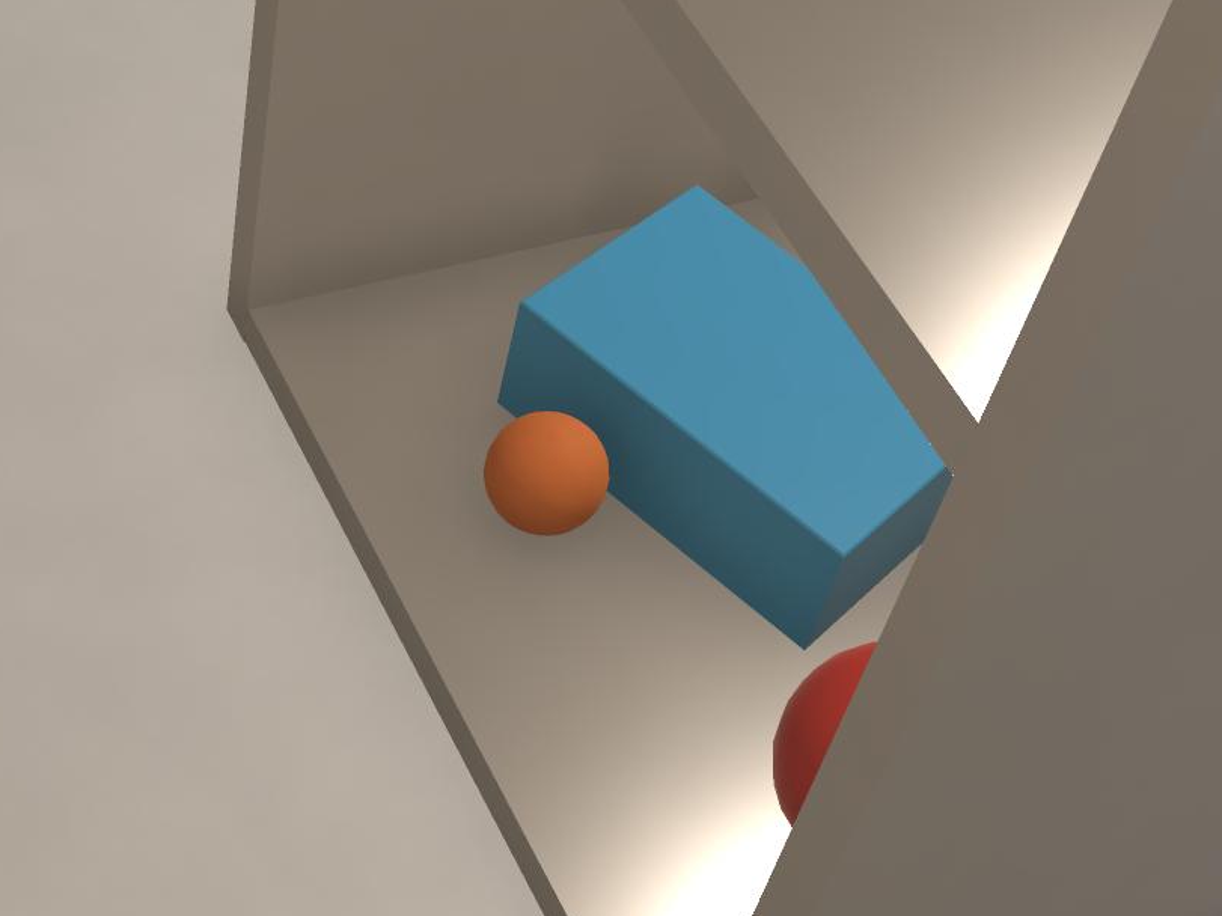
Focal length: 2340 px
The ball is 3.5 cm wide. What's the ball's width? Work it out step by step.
Actual size ≈ 3.5 cm (as stated)
Answer: 3.5 cm
